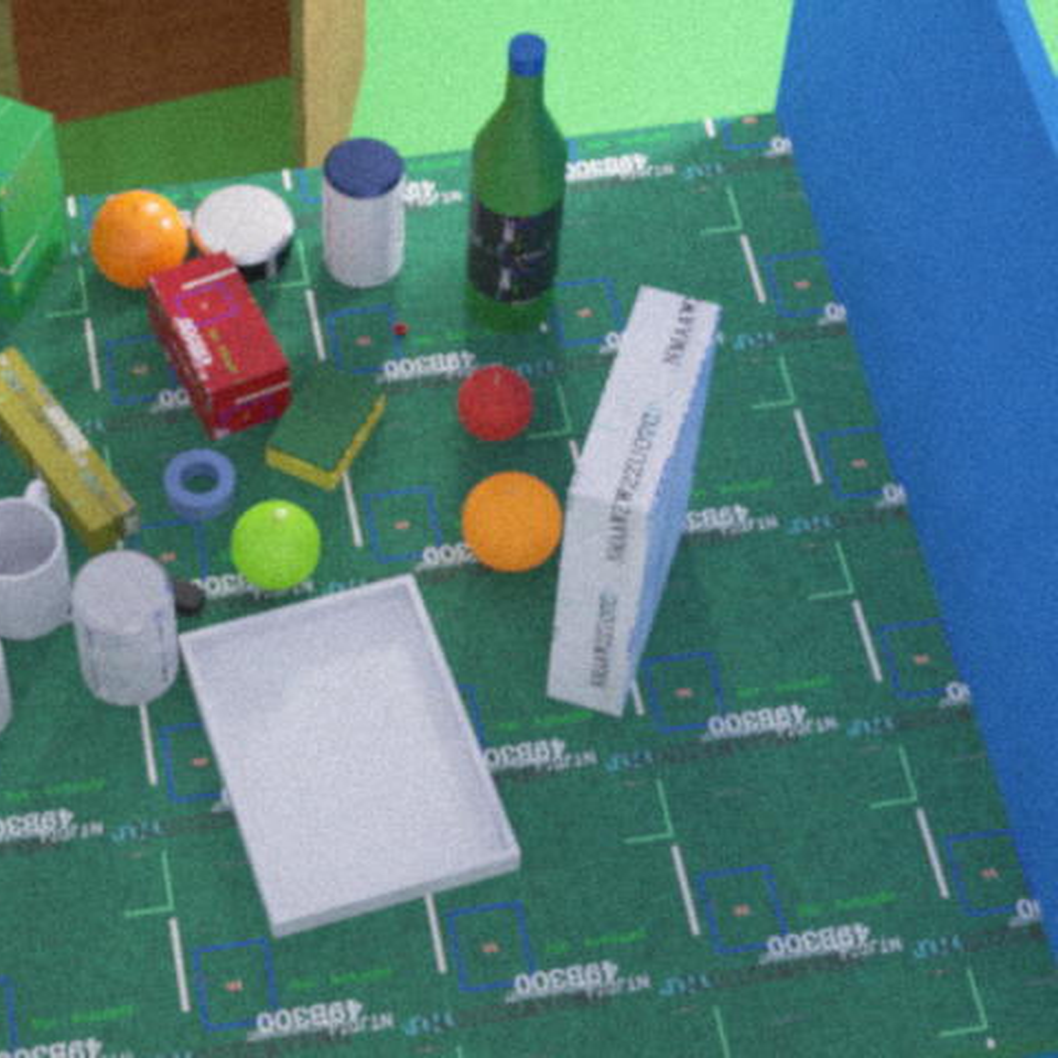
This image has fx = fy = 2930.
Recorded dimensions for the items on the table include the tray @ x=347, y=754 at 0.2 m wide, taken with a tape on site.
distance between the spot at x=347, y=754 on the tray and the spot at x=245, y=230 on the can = 0.5 m
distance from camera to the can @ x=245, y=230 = 2.6 m
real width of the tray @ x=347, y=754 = 0.2 m
